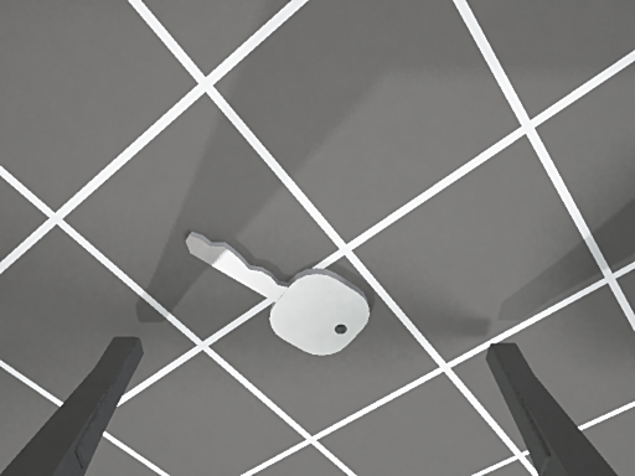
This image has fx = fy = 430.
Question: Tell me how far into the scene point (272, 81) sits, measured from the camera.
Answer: 0.105 m

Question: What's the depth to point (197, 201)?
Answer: 0.119 m

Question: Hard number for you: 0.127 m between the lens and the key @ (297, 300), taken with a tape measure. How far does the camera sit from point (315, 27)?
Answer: 0.098 m

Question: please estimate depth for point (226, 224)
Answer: 0.12 m

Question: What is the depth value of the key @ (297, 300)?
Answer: 0.127 m

